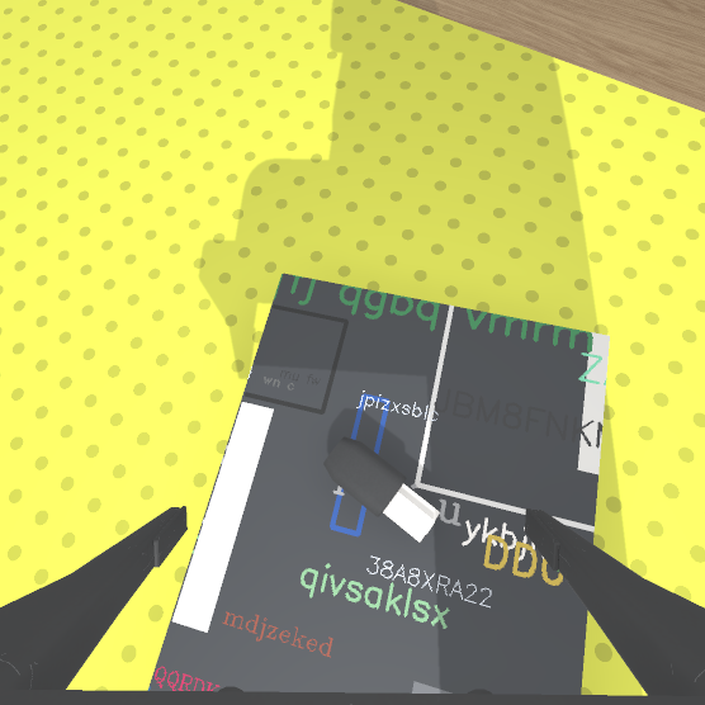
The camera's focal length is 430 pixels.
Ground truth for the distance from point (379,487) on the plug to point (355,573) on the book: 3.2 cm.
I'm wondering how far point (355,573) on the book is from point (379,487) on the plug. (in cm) 3.2 cm
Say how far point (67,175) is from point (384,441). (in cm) 24 cm
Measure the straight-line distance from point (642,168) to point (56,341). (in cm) 31.3 cm
